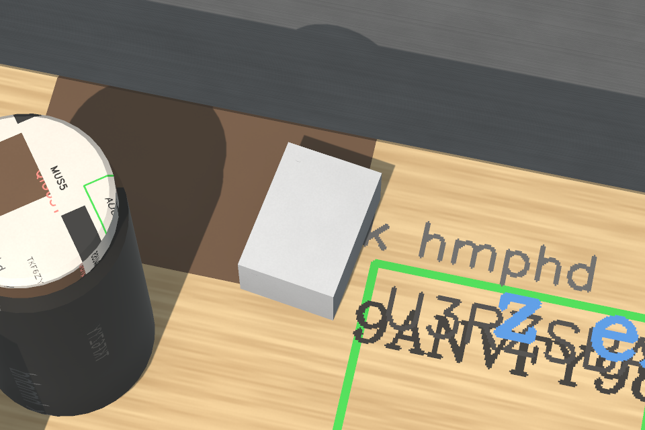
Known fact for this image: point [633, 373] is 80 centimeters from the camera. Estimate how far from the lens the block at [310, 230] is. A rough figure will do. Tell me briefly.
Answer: Depth: 80 centimeters.
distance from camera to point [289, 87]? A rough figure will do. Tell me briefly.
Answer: 138 centimeters.
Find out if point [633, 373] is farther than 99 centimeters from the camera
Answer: no
